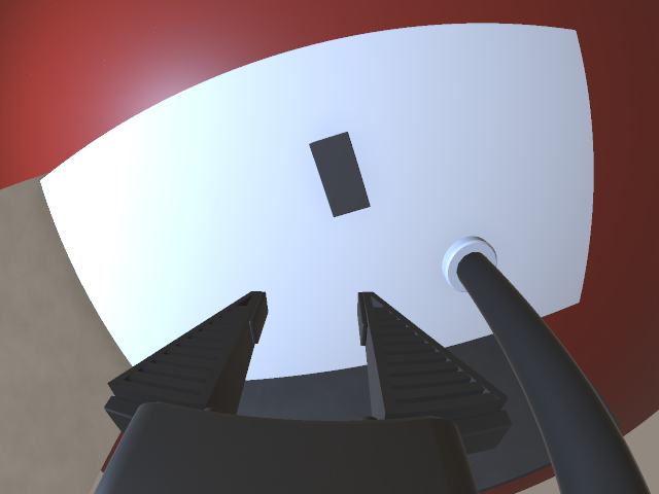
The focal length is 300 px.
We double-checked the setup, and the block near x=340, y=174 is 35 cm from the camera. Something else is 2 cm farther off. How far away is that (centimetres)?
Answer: 37 cm
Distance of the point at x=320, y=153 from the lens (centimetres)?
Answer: about 34.1 cm
